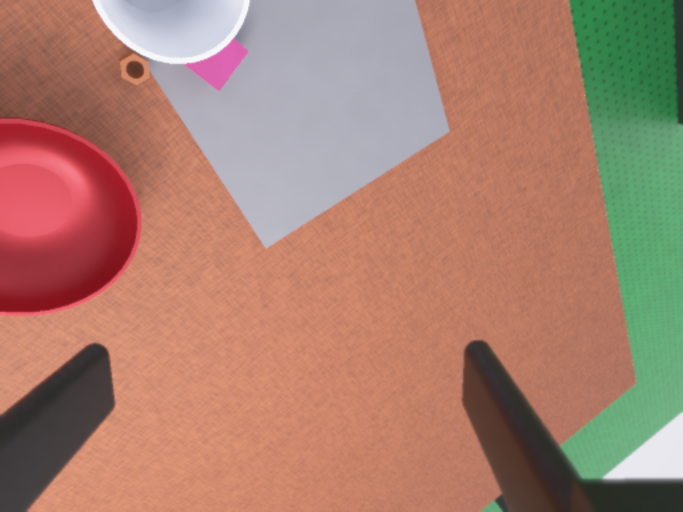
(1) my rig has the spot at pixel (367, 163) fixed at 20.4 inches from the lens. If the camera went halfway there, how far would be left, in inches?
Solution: 10.2
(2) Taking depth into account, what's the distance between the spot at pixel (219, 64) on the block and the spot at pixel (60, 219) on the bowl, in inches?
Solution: 7
